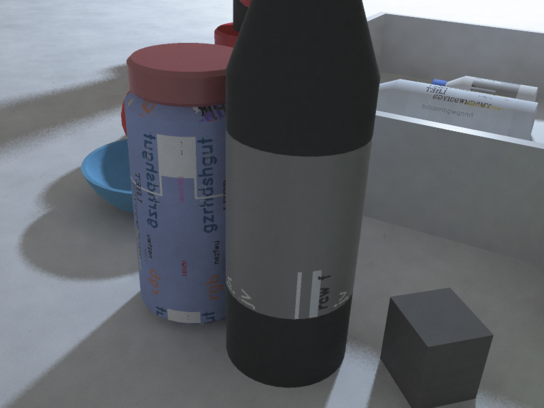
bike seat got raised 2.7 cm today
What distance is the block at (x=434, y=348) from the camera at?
Approximately 24 cm.
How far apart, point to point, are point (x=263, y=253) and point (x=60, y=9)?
Approximately 98 cm.
